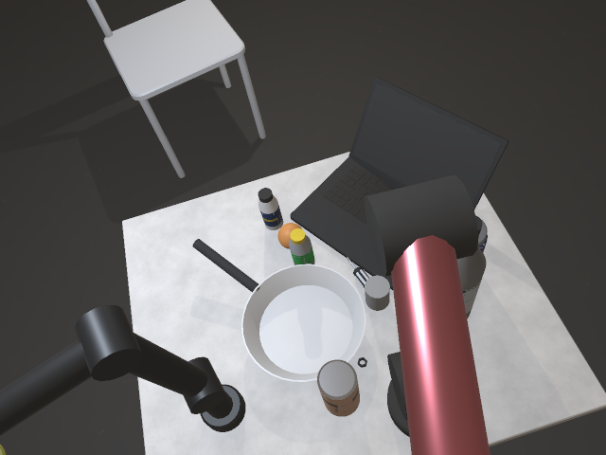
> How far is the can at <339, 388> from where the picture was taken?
84.7 centimetres
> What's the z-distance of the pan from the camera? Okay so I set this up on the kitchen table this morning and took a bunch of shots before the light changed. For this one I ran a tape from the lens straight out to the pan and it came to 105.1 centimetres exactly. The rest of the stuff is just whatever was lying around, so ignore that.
105.1 centimetres
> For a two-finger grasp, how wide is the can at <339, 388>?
6.3 centimetres
